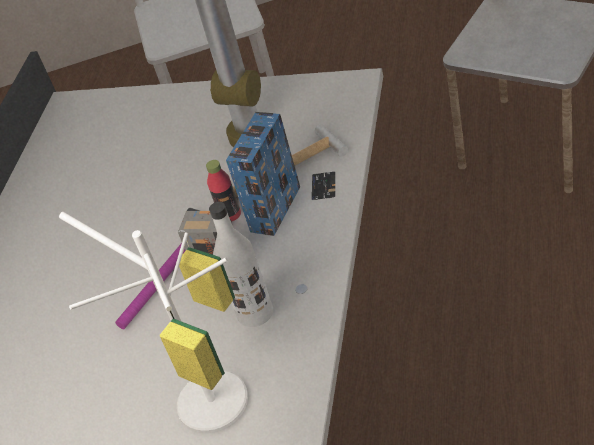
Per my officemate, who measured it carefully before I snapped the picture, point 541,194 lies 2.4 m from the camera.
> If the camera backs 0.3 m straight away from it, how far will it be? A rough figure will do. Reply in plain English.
That comes to 2.7 m.
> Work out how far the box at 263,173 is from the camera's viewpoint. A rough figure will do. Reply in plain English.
The box at 263,173 is at a depth of 1.5 m.
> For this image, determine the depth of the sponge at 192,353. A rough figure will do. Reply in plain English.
In camera coordinates, the sponge at 192,353 has a depth of 1.1 m.
